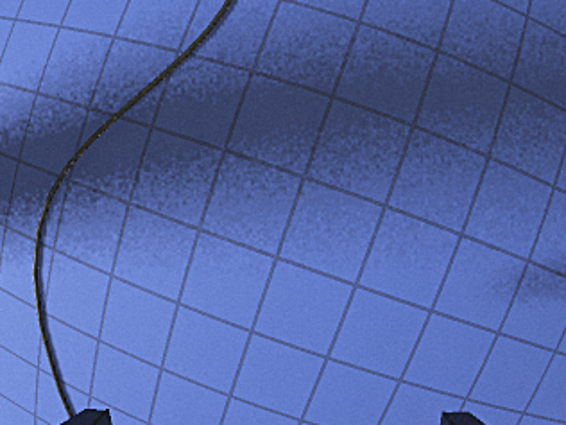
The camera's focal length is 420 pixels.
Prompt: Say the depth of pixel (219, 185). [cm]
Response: 19.7

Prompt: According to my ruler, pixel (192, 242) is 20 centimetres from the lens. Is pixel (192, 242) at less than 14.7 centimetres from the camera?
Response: No

